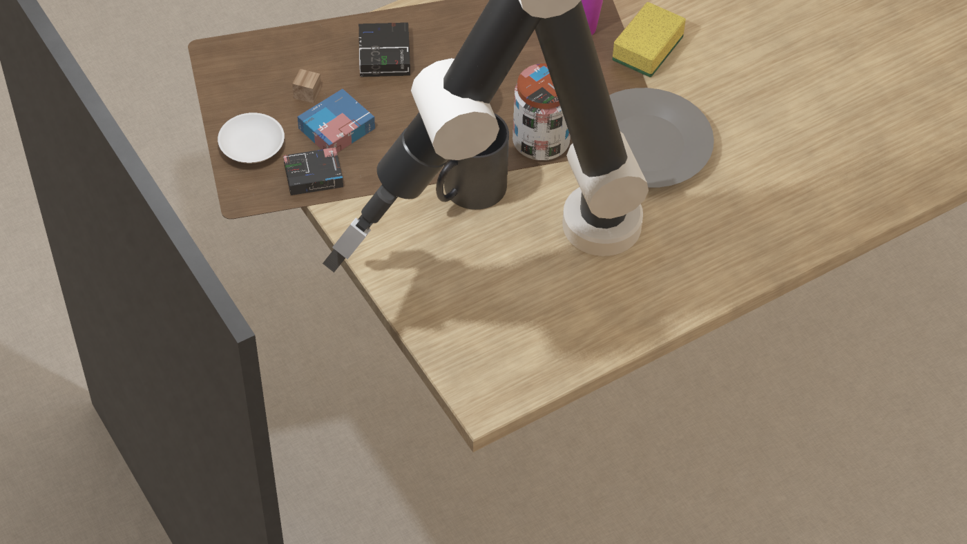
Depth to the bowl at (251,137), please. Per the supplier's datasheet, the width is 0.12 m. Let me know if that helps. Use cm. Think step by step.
Real size ≈ 12.0 cm (from the question)
Opposite edges: (218, 142), (283, 133)
Size in the image = √((283 - 218)² + (142 - 133)²) = 66 px
Focal length ≈ 1900 px
Depth = focal length × real size / size in the image = 1900 × 12.0 / 66 = 345.5 cm
